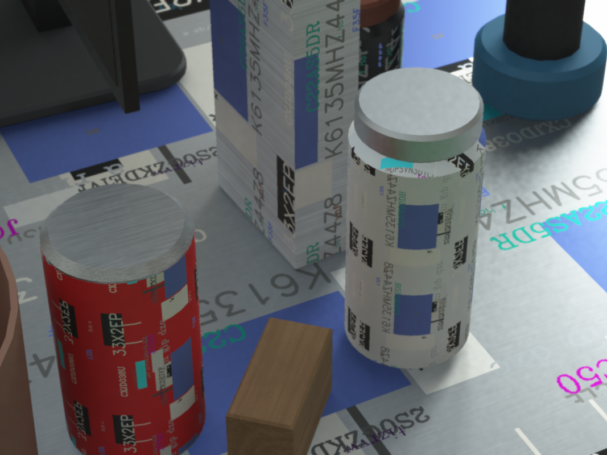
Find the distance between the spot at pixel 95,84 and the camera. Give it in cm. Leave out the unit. 92.8
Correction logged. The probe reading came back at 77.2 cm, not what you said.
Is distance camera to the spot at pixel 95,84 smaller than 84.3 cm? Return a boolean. true
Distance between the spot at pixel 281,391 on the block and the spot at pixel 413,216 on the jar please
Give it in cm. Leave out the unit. 8.2
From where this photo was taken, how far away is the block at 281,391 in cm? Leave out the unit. 56.3
